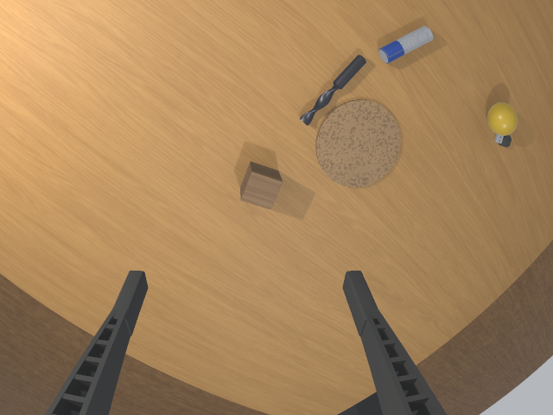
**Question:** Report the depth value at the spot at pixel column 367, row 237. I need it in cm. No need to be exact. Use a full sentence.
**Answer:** The spot at pixel column 367, row 237 has a depth from the camera of 42 cm.

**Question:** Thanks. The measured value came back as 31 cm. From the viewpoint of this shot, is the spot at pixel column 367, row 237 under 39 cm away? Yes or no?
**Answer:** Yes

